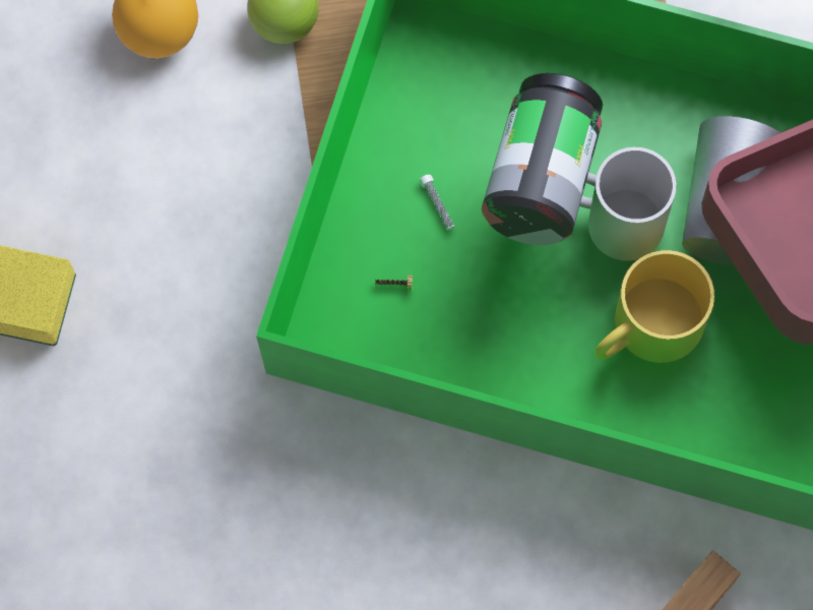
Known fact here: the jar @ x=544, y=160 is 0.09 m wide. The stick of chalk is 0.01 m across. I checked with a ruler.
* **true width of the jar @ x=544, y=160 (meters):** 0.09
